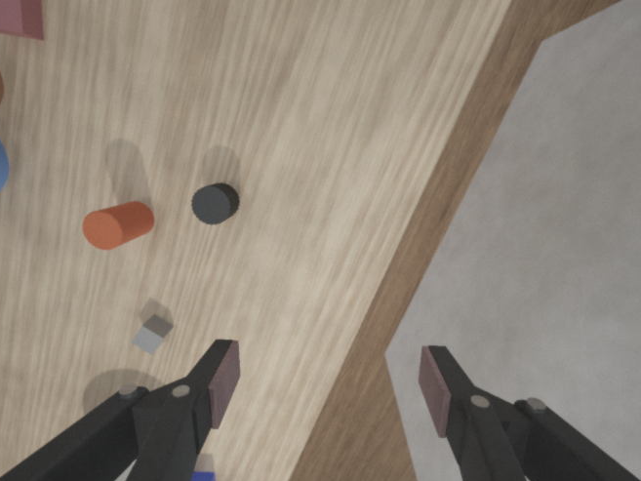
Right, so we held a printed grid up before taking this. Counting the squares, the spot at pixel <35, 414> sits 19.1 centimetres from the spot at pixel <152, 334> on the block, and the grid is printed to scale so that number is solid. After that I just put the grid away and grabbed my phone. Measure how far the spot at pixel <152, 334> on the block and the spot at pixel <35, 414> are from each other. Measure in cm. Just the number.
19.1

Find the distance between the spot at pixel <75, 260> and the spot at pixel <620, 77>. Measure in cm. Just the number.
75.2

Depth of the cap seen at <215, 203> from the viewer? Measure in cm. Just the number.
25.9

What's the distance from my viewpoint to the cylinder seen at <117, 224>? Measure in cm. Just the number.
24.5

